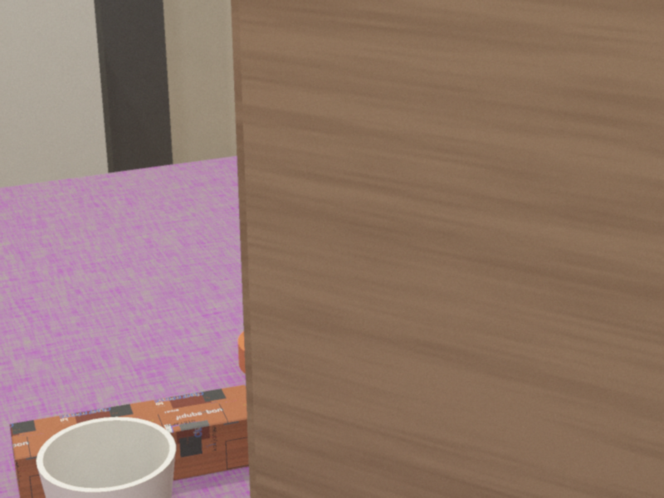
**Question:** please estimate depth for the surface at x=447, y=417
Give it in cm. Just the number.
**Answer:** 53.6

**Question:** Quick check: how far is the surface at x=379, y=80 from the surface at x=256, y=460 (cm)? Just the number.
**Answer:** 21.7

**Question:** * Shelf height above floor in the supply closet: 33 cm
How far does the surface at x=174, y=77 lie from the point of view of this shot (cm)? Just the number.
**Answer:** 388.8

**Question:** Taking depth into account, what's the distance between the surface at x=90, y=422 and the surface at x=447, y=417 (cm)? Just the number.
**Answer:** 21.7

